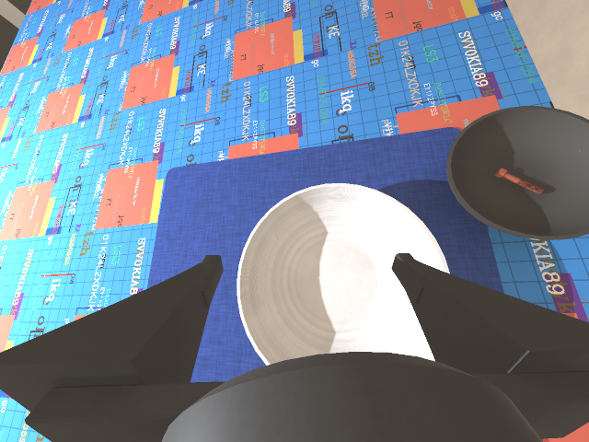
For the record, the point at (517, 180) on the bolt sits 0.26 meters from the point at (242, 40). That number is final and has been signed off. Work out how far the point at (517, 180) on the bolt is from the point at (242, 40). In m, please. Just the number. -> 0.26
